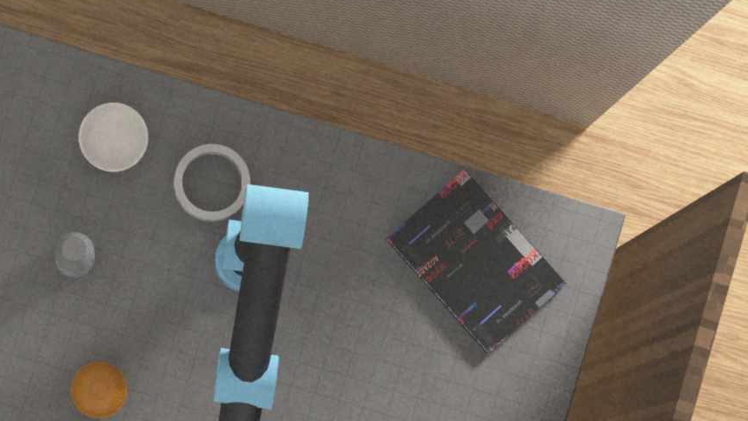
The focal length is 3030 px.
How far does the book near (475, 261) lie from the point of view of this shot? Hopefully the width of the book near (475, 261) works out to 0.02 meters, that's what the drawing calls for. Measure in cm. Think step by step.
Physical size ≈ 13.4 cm
Opposite edges: (436, 296), (514, 226)
Apparent size = √((514 − 436)² + (296 − 226)²) = 105 px
Depth = focal length × physical size ÷ apparent size = 3030 × 13.4 ÷ 105 = 386.7 cm
